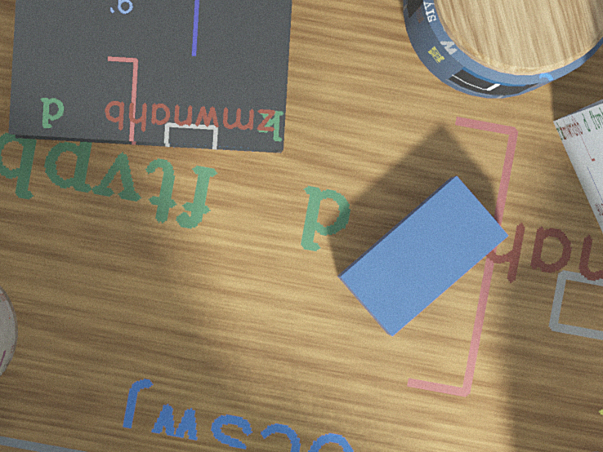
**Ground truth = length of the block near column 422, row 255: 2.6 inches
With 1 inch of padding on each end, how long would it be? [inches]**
4.6 inches

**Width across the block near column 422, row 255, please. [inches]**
around 1.4 inches

